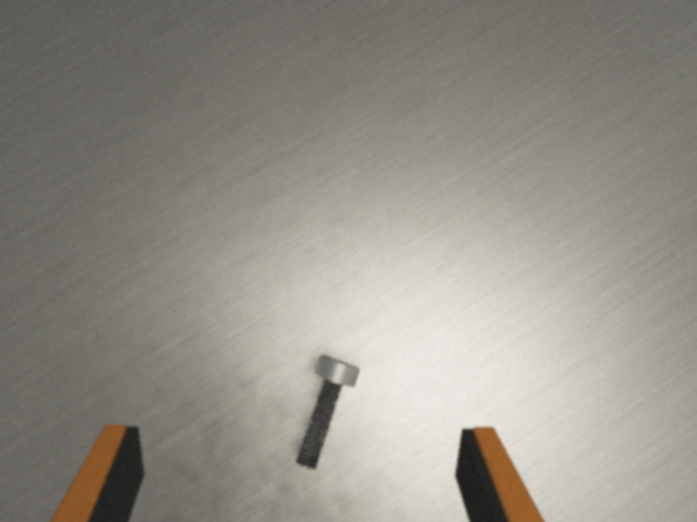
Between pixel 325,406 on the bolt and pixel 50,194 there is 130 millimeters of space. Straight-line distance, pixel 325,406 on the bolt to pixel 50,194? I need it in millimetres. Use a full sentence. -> The vector from pixel 325,406 on the bolt to pixel 50,194 has a length of 130 millimeters.
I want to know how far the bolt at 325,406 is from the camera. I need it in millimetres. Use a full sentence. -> Seen from the camera, the bolt at 325,406 lies at a depth of 190 millimeters.
